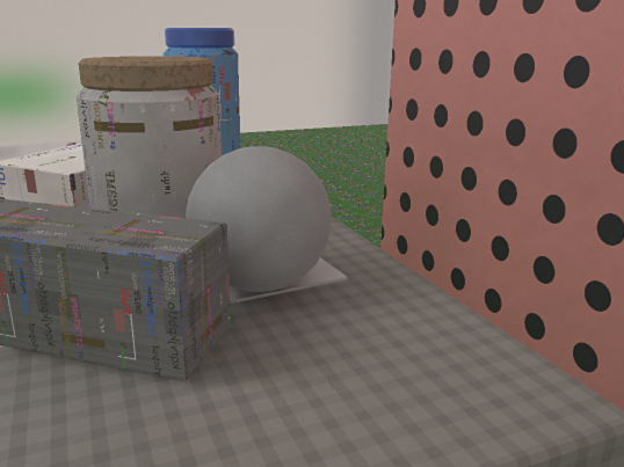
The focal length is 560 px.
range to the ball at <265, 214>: 22.7 centimetres
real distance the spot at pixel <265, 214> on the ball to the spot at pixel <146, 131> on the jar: 10.6 centimetres
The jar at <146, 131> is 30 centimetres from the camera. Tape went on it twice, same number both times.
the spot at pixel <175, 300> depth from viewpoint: 18.9 centimetres
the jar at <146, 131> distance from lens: 30 centimetres
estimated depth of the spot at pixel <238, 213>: 23.1 centimetres
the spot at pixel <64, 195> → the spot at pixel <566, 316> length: 42.7 centimetres
